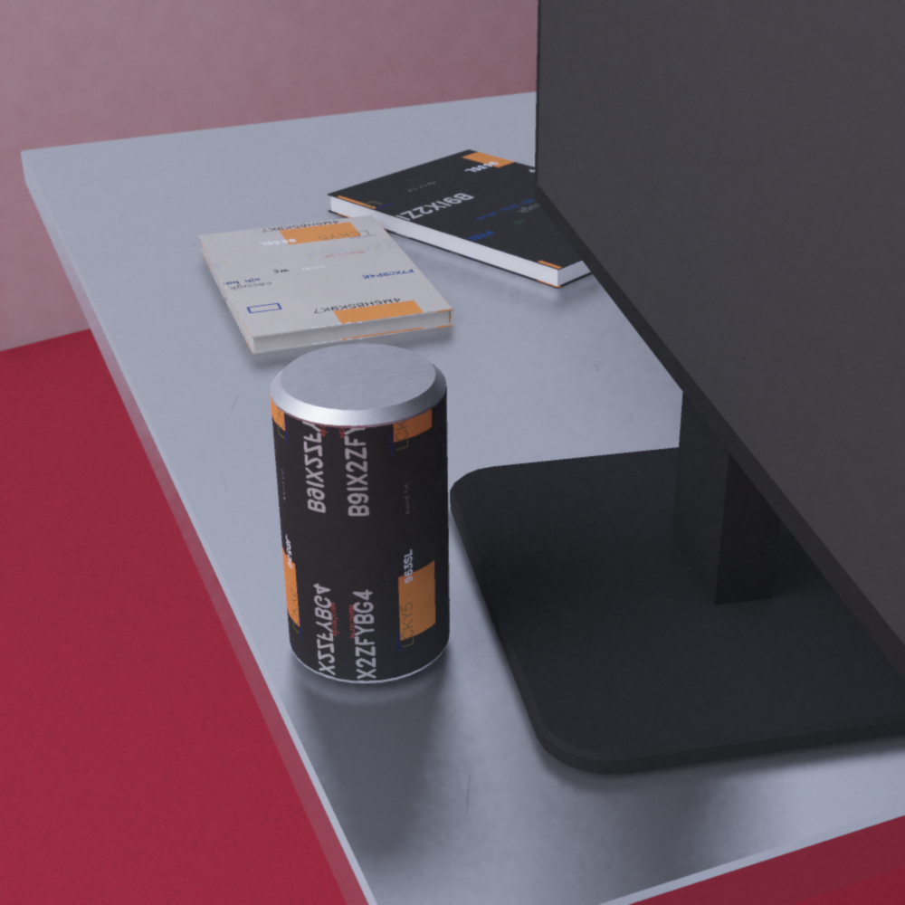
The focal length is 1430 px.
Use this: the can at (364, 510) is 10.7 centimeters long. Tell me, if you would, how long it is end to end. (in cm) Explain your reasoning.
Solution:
True size ≈ 10.7 cm (as stated)
There's nothing to calculate: the length is 10.7 cm.
